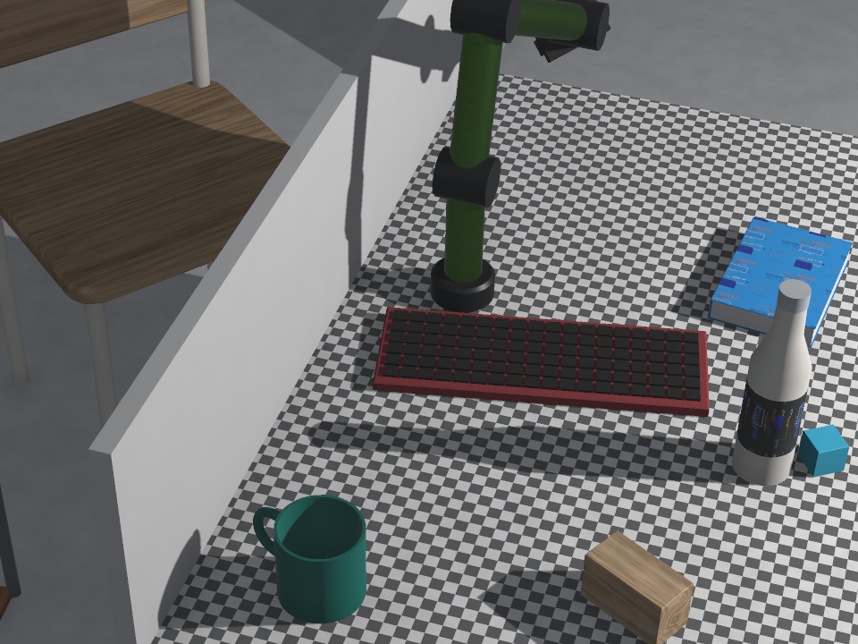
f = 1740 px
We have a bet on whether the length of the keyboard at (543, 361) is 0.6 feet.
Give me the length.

roughly 1.2 feet

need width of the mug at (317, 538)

roughly 0.3 feet

